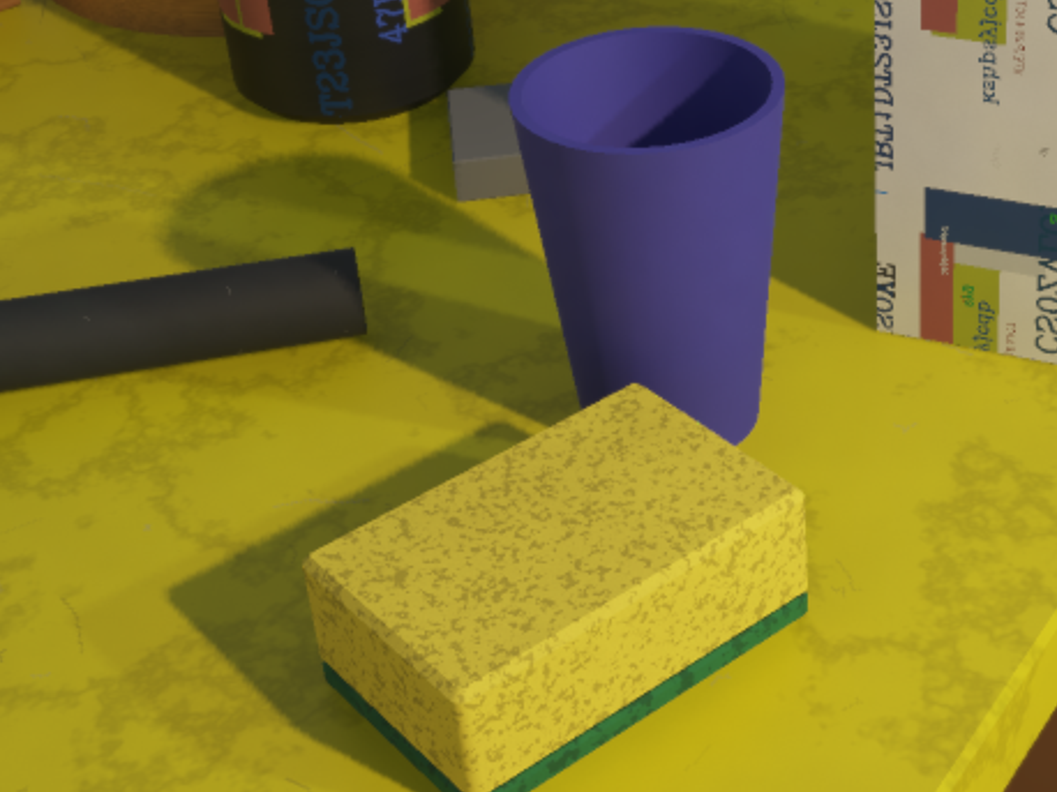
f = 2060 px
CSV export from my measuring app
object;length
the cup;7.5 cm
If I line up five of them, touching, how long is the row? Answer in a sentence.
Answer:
It works out to 37.5 cm.
